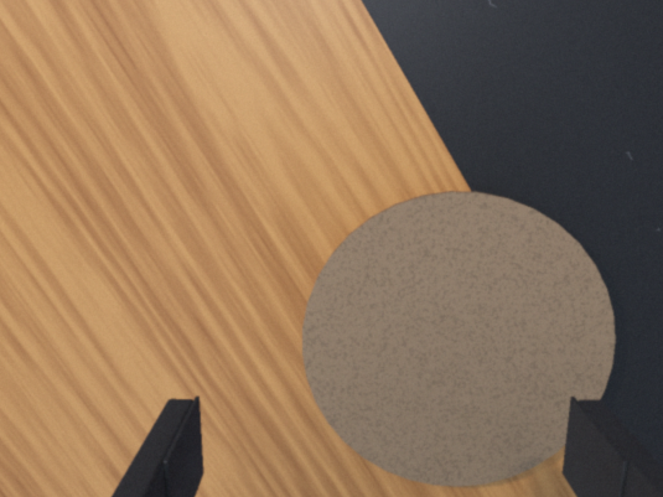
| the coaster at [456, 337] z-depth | 0.176 m |
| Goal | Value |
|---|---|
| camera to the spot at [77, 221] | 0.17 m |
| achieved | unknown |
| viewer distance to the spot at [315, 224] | 0.177 m |
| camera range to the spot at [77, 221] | 0.183 m |
